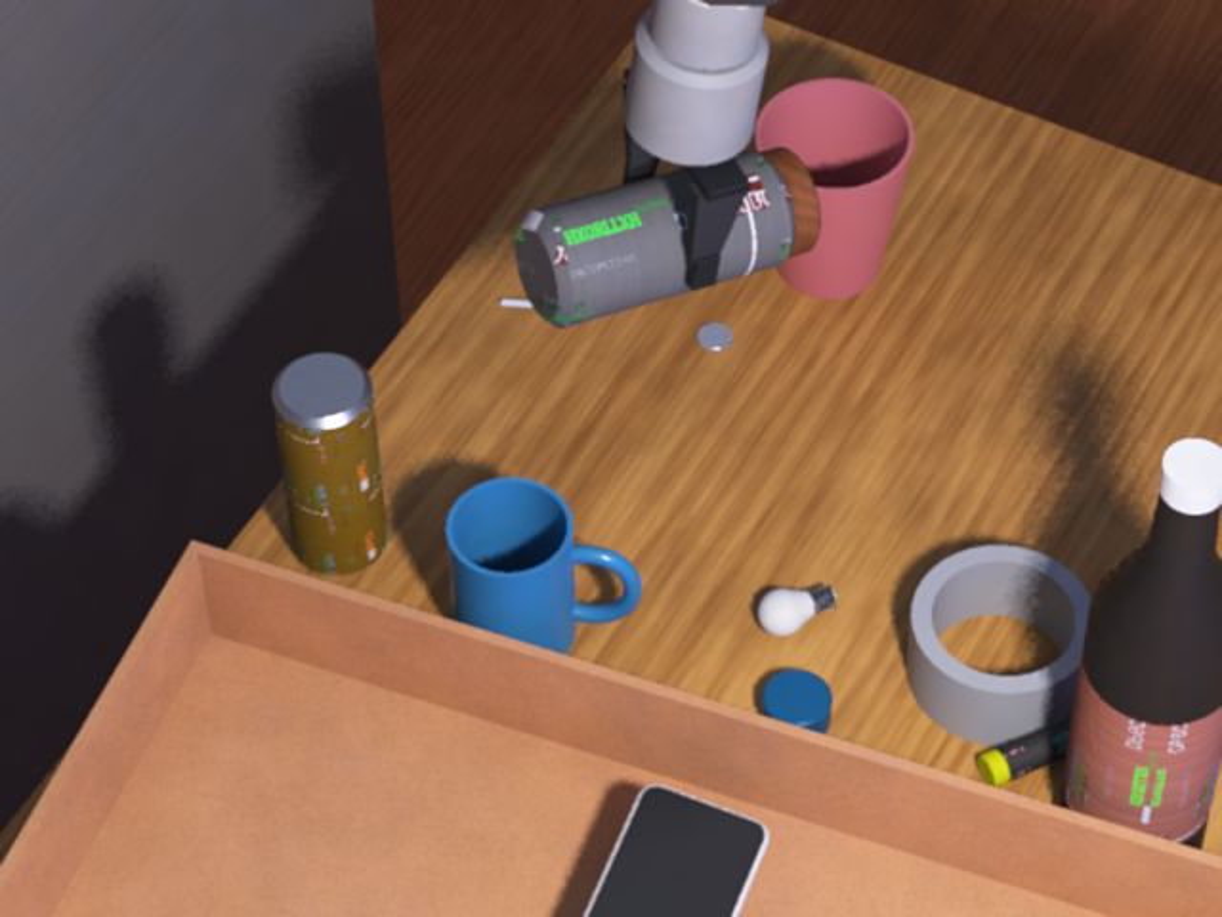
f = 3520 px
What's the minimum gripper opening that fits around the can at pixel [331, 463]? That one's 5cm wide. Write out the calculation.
Physical size ~ 5.0 cm (from the question)
Answer: 5.0 cm
